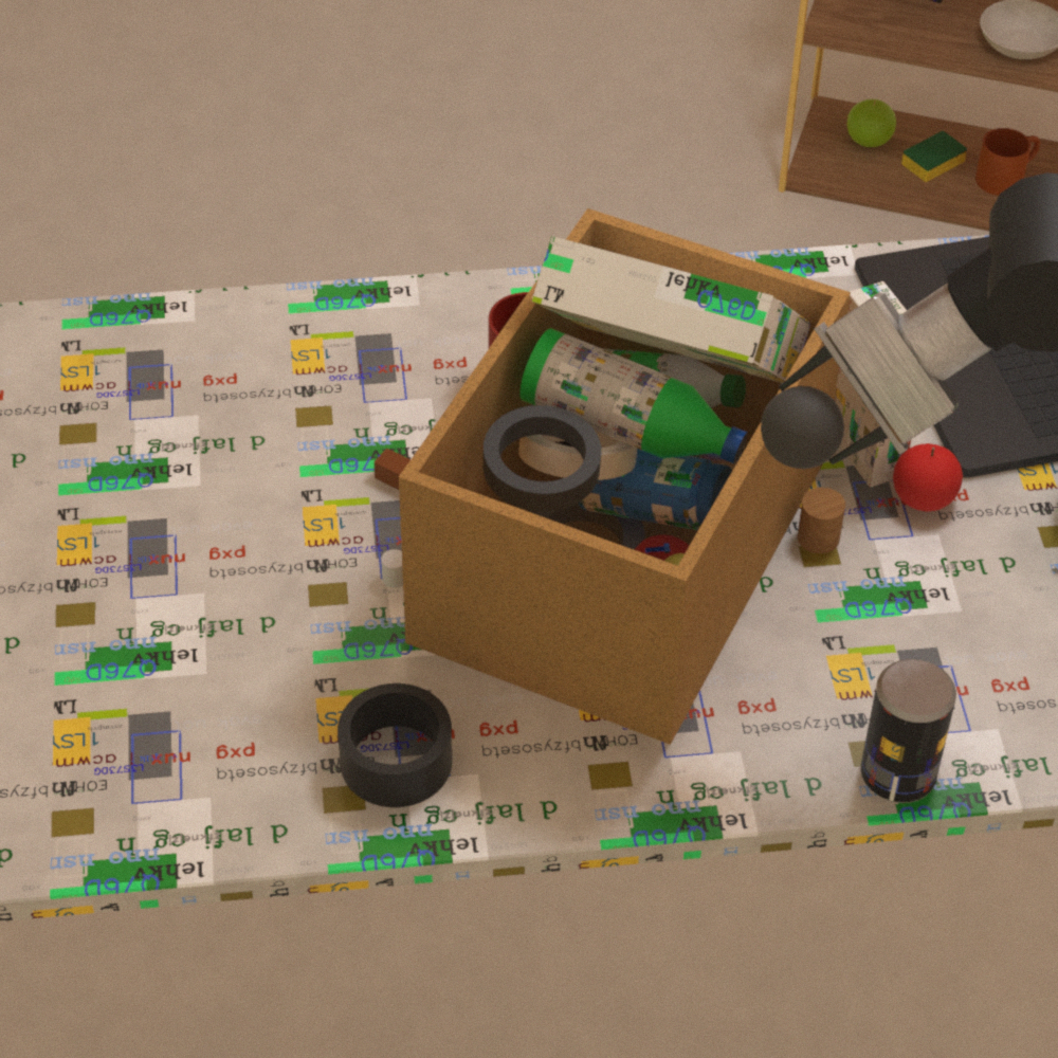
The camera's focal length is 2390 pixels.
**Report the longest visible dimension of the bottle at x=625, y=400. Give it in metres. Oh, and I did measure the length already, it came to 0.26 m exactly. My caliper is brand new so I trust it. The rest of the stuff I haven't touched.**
0.26 m

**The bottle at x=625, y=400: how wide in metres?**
0.09 m

